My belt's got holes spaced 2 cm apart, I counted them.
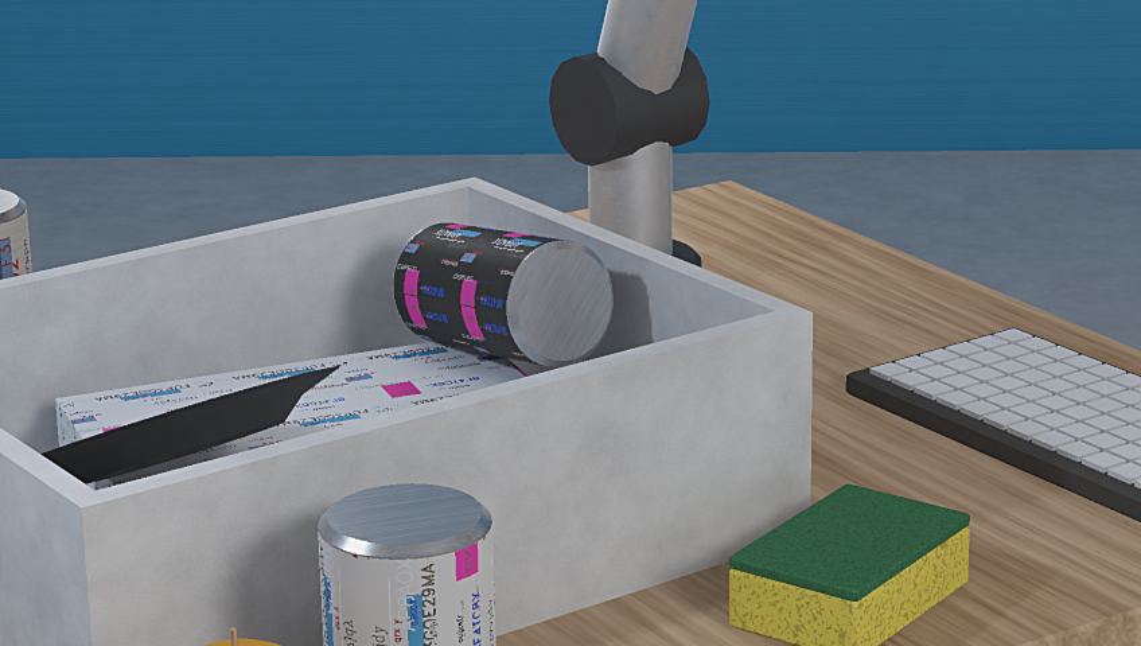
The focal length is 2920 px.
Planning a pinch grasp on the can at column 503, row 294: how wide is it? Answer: 6 cm
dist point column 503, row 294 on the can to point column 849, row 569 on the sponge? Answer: 25 cm
